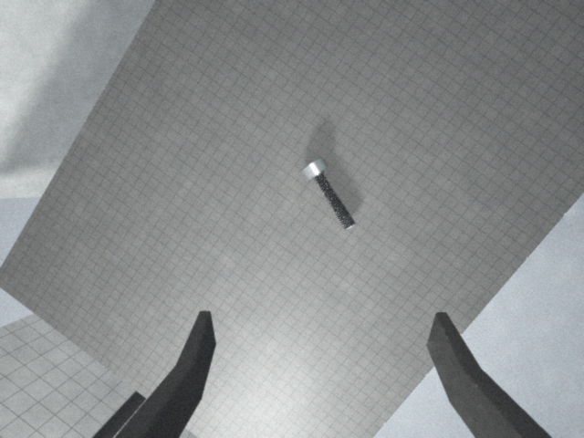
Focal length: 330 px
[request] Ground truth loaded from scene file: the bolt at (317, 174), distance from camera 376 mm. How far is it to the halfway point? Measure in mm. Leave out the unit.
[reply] 188
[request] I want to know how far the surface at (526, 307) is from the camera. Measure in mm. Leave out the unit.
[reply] 1064
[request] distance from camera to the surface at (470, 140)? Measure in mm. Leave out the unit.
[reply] 377
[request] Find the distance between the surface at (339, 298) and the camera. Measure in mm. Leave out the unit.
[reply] 410
